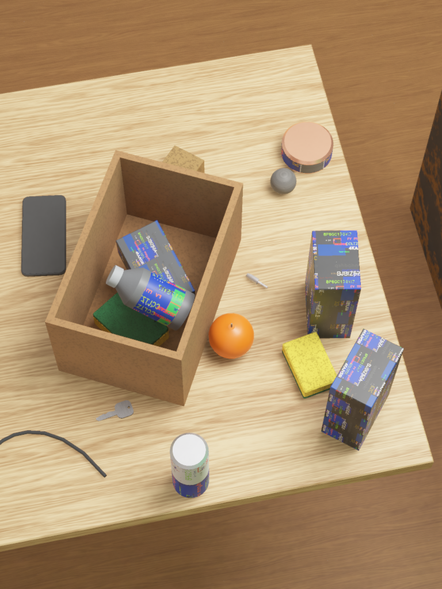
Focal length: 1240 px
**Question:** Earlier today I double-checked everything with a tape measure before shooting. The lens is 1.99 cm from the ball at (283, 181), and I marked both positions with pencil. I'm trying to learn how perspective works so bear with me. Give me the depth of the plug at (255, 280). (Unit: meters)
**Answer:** ~1.94 m

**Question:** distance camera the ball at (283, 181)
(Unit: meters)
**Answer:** I think there's been a mix-up: it looks like 1.99 m, not 1.99 cm.

